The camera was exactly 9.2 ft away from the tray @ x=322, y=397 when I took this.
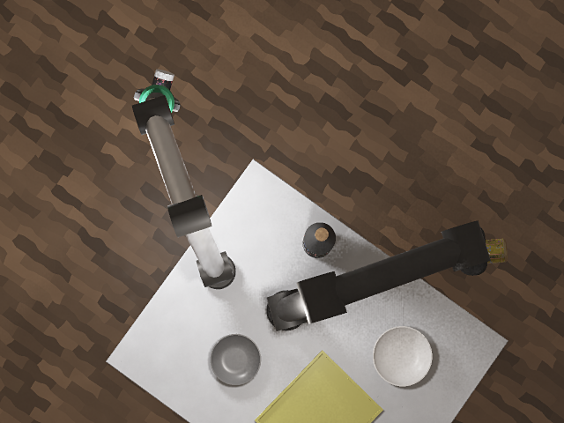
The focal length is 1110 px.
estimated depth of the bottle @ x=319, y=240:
8.3 ft
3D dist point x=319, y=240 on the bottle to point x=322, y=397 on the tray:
1.6 ft
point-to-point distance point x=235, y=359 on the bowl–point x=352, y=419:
1.1 ft
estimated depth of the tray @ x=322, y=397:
9.2 ft
